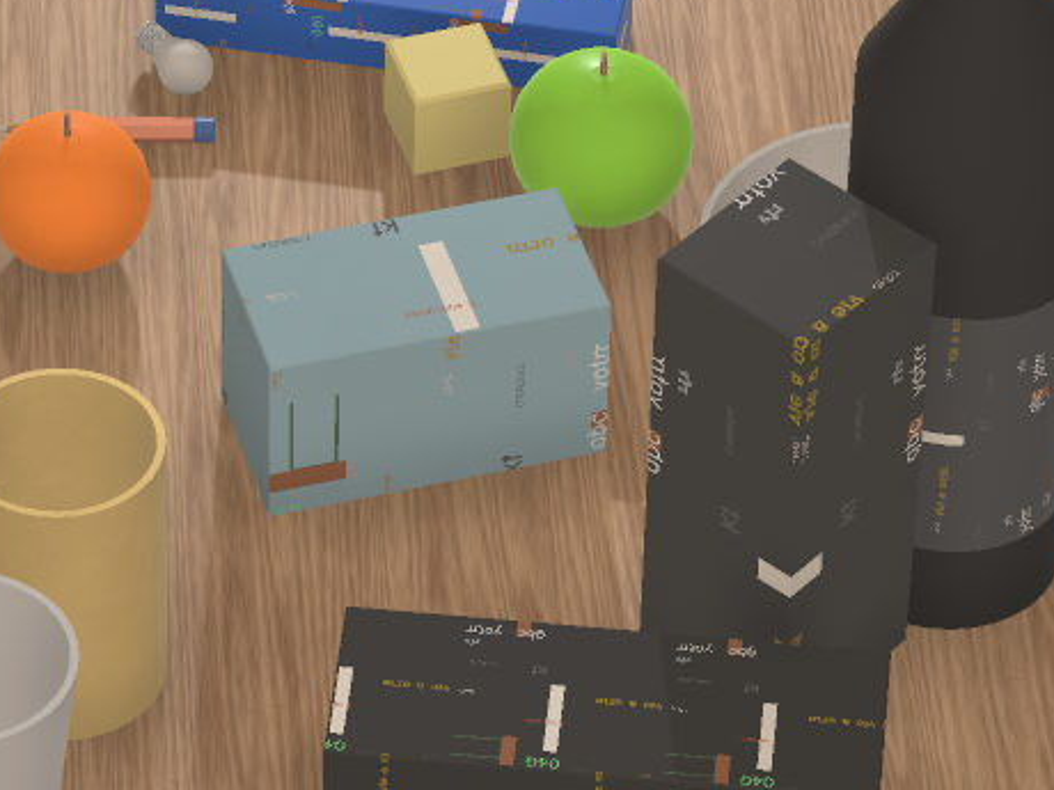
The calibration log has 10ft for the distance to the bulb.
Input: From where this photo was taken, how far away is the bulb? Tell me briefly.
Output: Depth: 10ft.
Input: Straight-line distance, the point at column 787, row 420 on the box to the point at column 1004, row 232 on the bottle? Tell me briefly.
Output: It comes to 0.3ft.
